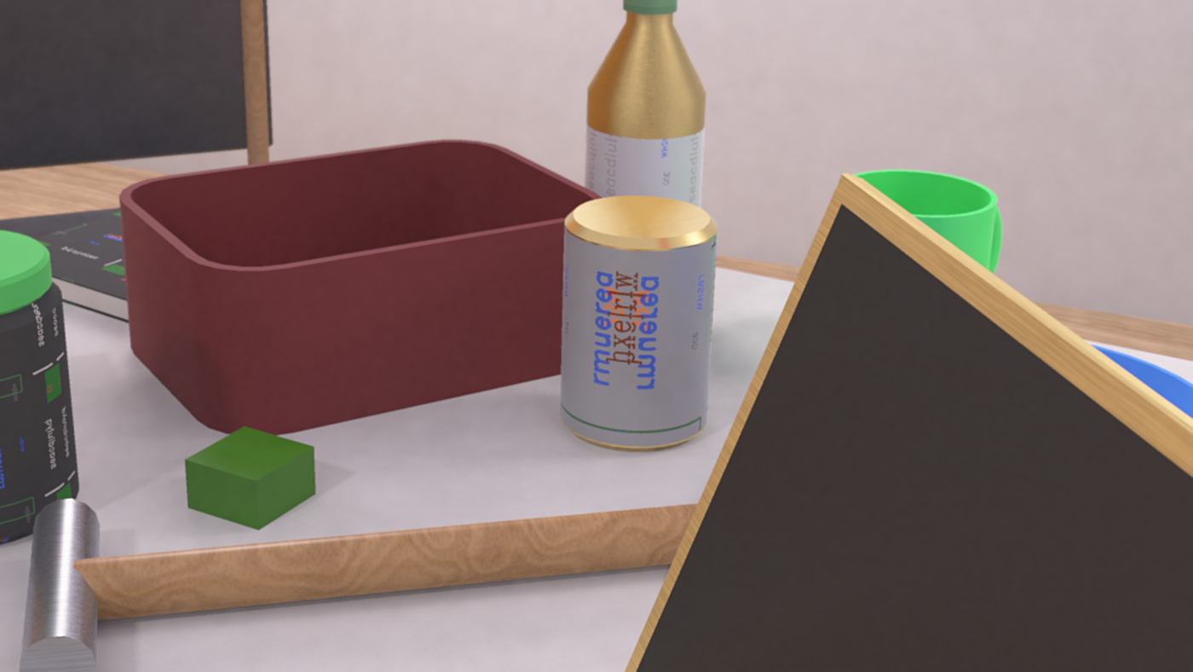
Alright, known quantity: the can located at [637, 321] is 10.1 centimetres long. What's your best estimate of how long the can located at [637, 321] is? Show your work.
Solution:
Physical span ~ 10.1 cm (from the question)
So the length is 10.1 cm.
